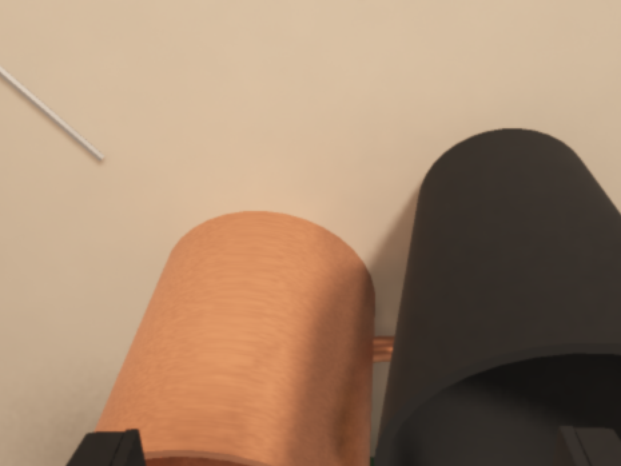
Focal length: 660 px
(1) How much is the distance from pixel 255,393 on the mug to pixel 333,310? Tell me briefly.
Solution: About 1.9 inches apart.
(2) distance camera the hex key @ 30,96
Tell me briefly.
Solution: About 8.9 inches from the camera.
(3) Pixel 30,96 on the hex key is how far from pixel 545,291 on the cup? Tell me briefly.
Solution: Approximately 7.1 inches.
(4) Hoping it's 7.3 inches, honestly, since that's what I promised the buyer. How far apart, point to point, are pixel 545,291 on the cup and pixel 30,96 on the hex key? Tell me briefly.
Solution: I get 7.1 inches.
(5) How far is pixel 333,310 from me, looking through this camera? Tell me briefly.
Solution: Its depth is about 8.8 inches.
